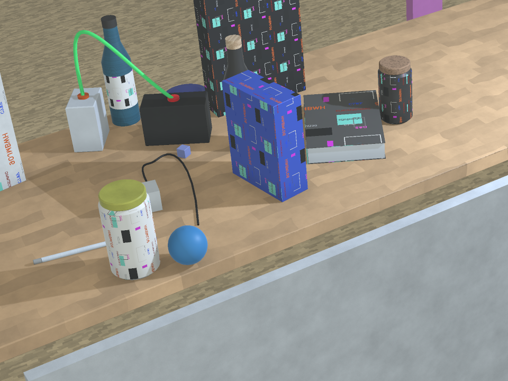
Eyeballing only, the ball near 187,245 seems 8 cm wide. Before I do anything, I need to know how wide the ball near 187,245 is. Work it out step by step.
Depth ≈ 178.9 cm
Endpoints: (168, 245), (207, 245)
Size in pixels = 207 - 168 = 39 px
Focal length ≈ 1080 px
Real size = depth · size in pixels / focal length = 178.9 · 39 / 1080 = 6.5 cm
